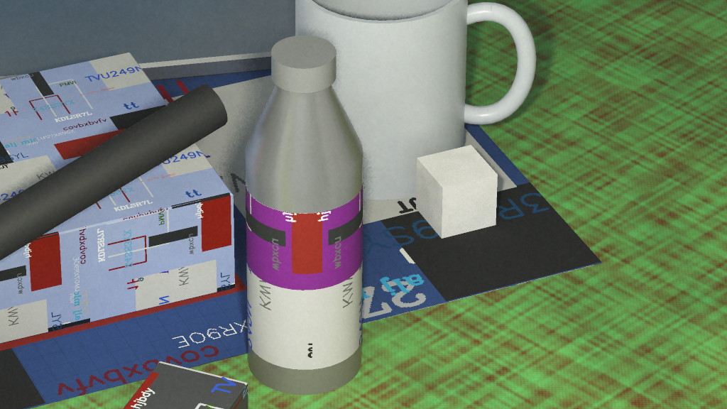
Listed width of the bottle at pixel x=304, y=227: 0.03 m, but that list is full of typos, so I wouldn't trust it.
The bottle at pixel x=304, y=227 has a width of 0.05 m.
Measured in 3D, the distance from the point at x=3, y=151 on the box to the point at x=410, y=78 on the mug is 0.21 m.
